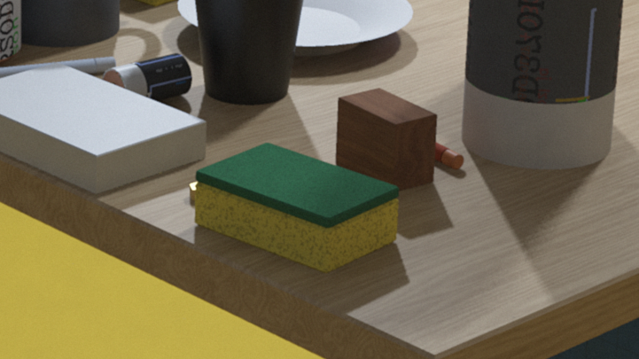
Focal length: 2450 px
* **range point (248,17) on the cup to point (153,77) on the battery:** 0.07 m
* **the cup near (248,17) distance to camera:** 1.47 m
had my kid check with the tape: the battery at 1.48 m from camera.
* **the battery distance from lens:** 1.48 m
